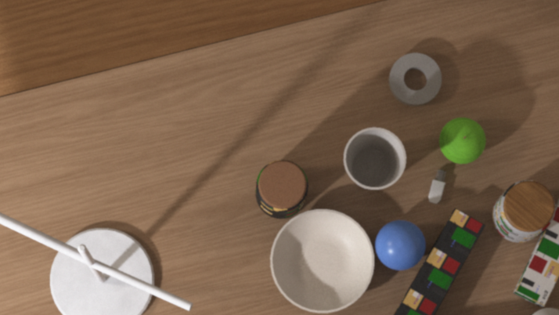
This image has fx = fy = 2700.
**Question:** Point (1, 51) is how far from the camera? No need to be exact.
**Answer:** 4.4 m

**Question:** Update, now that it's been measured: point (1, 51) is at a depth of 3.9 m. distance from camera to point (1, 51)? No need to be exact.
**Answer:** 3.9 m

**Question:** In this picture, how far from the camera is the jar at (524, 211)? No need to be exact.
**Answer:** 3.1 m

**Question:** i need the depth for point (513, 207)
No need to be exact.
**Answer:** 3.1 m

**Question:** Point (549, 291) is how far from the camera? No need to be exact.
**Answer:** 3.2 m

